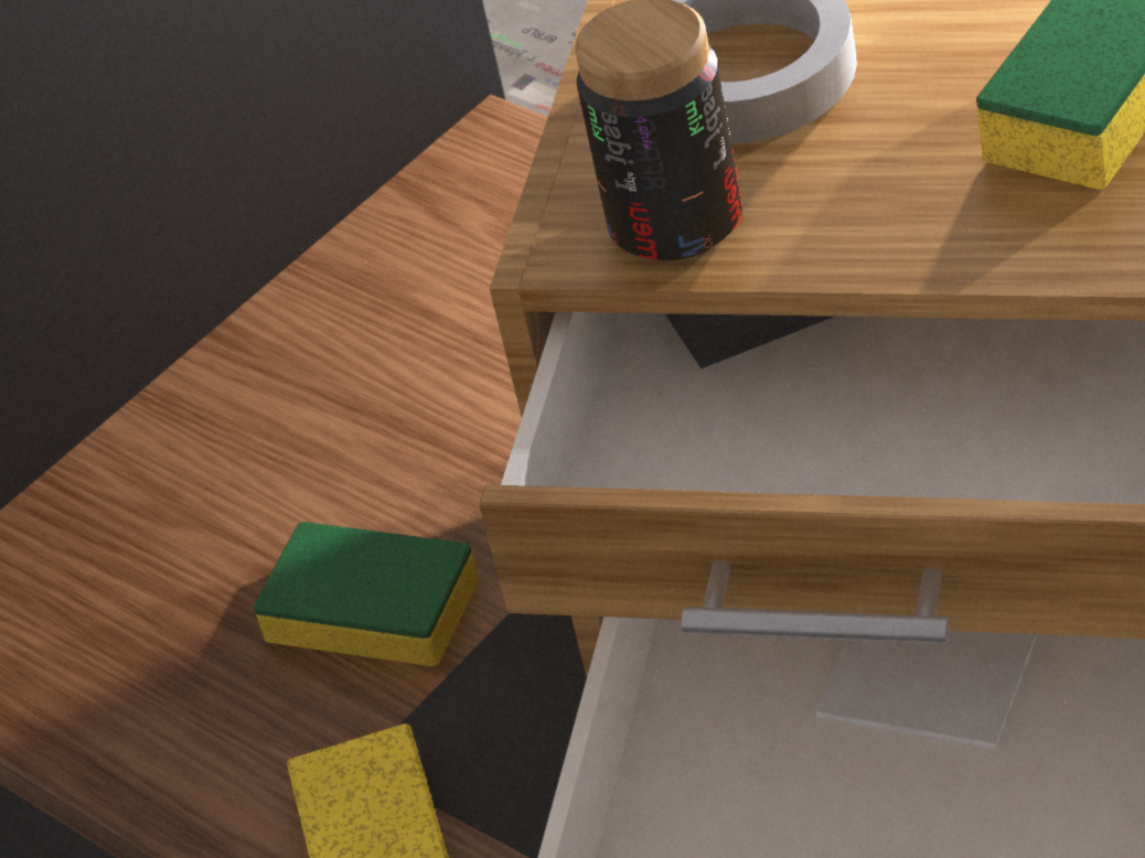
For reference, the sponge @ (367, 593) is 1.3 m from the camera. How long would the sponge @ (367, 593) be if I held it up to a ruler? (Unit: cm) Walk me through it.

Depth = 130.0 cm (given)
Edges: (269, 578), (465, 606)
Size in pixels = sqrt((465 - 269)^2 + (606 - 578)^2) = 198 px
Focal length ≈ 3180 px
Physical size = depth * size in pixels / focal length = 130.0 * 198 / 3180 = 8.1 cm
